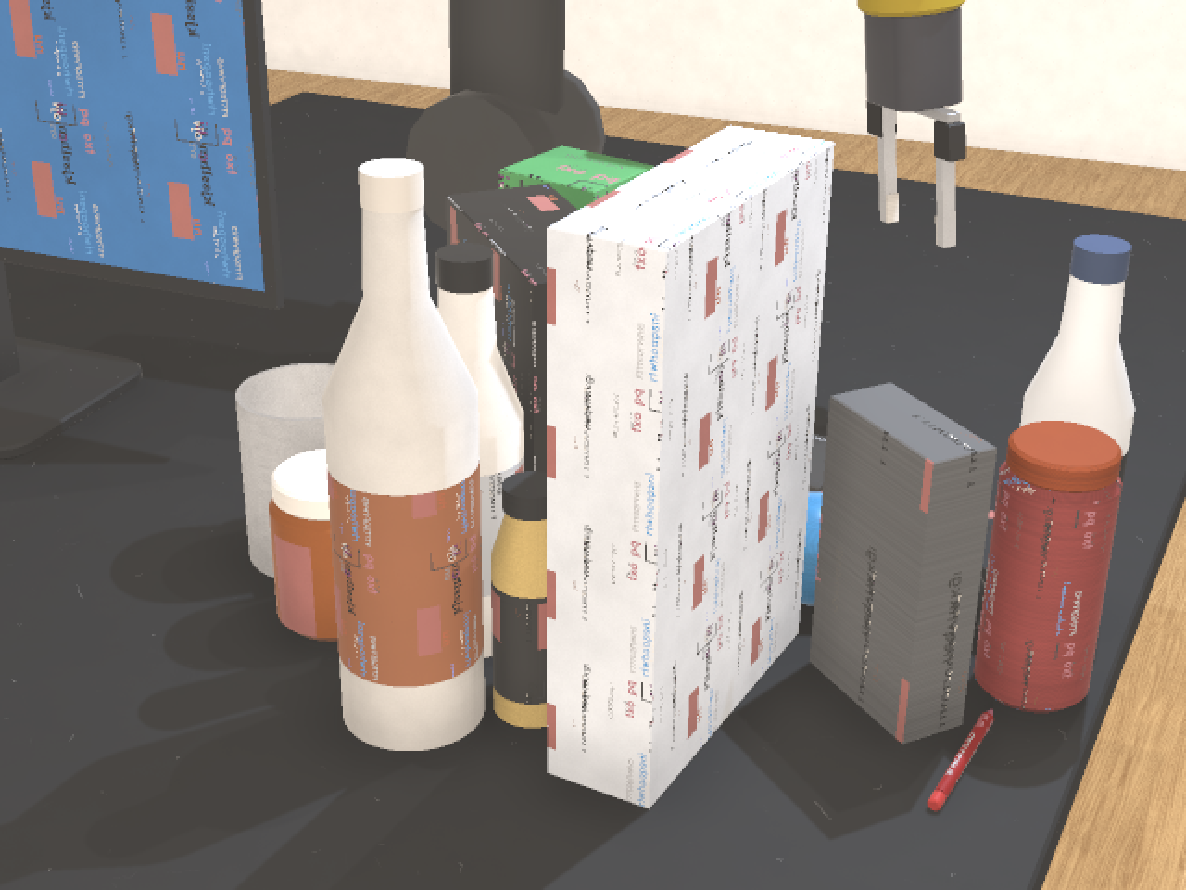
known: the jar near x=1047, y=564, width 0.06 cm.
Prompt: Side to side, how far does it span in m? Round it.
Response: That 0.06 cm doesn't fit this picture. I'd estimate 0.06m.

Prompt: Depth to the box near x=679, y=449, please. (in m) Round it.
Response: 0.79m

